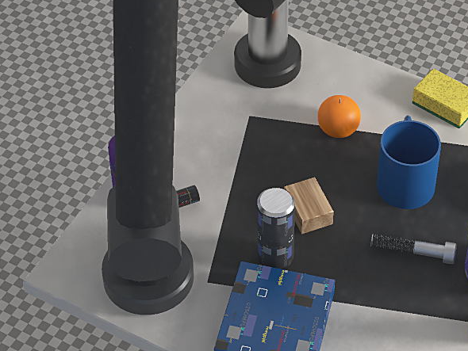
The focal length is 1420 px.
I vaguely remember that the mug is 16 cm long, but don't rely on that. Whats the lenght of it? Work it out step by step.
Depth ≈ 213.5 cm
Edge pixels: (401, 207), (414, 120)
Span in the image = sqrt((414 - 401)^2 + (207 - 120)^2) = 88 px
Physical span = depth * span in the image / focal length = 213.5 * 88 / 1420 = 13.2 cm
